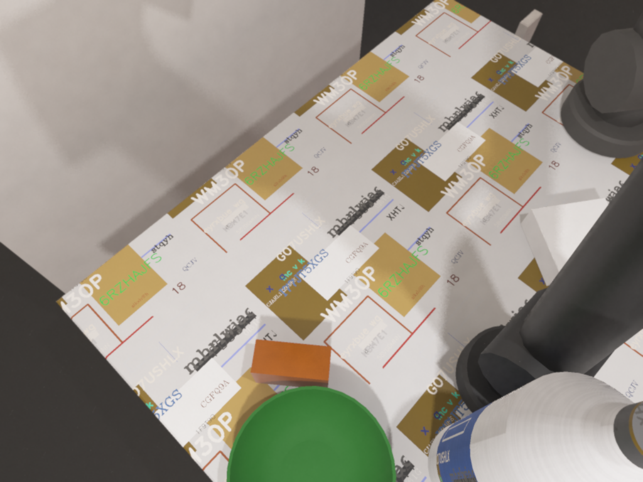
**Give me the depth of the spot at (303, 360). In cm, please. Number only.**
49.2

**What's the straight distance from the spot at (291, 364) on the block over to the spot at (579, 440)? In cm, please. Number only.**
29.1

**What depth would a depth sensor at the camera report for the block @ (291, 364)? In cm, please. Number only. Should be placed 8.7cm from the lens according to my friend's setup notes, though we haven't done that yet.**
49

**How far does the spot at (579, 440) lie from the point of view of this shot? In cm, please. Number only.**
24.9

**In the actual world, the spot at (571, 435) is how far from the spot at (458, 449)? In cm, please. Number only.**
15

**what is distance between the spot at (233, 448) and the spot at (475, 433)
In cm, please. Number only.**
22.6

